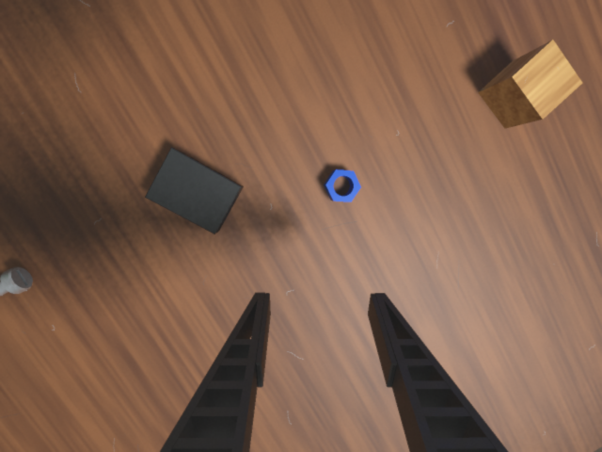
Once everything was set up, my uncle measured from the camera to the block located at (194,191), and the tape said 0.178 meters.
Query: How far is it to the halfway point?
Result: Going by the figure you gave, it's 0.089 meters.
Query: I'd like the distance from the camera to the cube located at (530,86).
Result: The depth is 0.175 meters.
